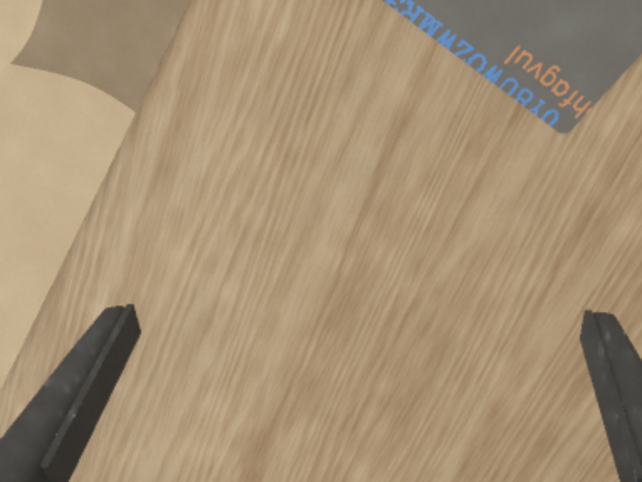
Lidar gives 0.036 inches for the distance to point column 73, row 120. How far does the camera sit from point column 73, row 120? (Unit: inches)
I think there's been a mix-up: it looks like 8.4 inches, not 0.036 inches.
